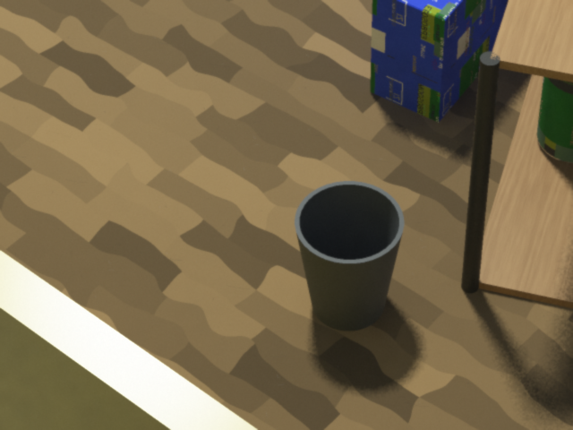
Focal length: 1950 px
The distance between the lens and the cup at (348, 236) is 130 centimetres.
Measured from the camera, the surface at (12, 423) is 81 centimetres away.
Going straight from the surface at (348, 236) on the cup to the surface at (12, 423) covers 52 centimetres.
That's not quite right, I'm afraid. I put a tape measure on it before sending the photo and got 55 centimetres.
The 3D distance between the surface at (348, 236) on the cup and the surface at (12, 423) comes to 55 centimetres.
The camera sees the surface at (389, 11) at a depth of 146 centimetres.
